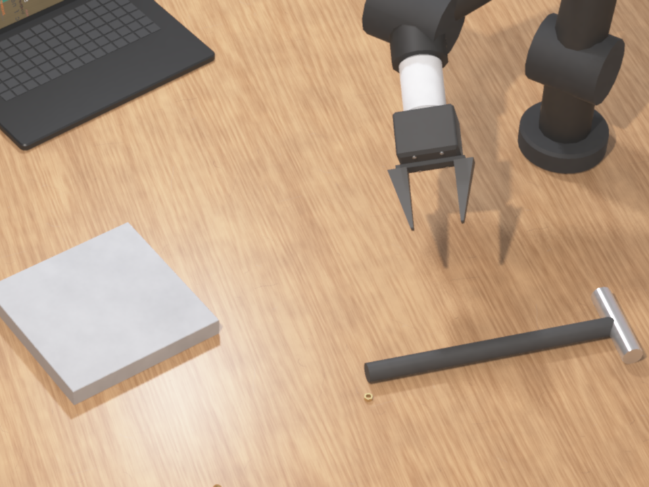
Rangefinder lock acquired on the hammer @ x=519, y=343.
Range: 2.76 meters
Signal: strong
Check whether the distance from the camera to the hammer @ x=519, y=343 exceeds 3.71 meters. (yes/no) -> no
